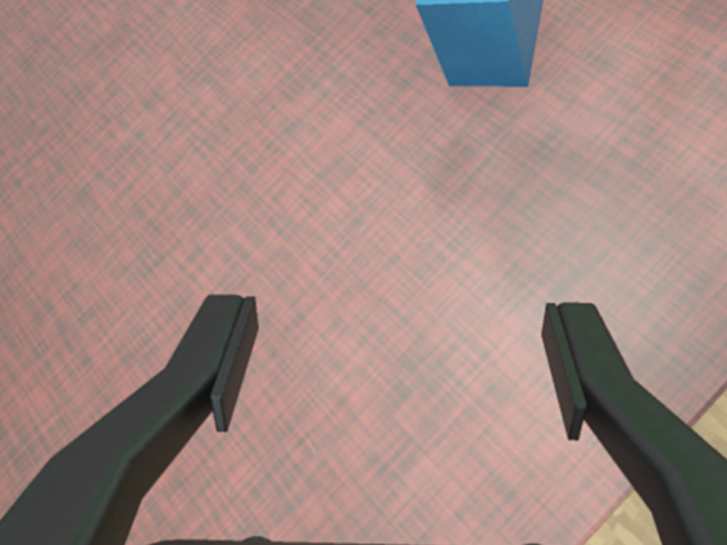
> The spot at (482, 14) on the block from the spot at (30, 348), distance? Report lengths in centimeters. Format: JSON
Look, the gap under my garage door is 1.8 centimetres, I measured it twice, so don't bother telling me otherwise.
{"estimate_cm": 37.4}
